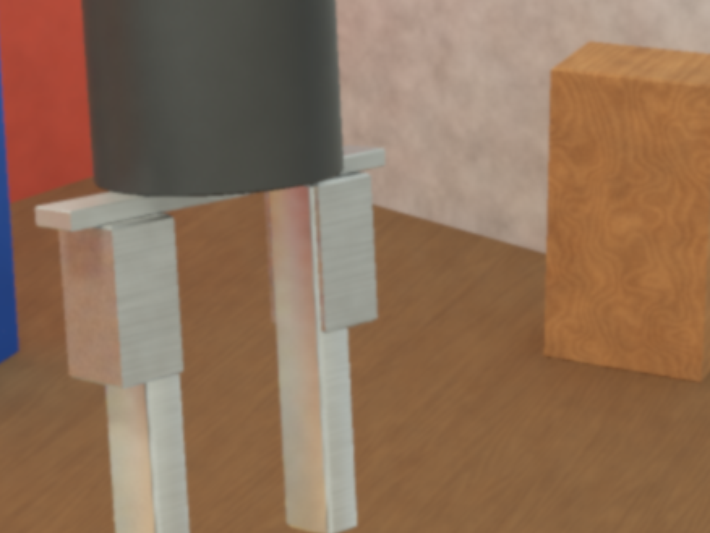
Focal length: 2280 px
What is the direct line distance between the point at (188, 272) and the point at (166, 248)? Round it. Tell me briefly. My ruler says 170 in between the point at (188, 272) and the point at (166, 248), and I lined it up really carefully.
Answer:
It comes to 170 in.
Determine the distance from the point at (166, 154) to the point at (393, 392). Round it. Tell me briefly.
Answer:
Straight line: 146 in.
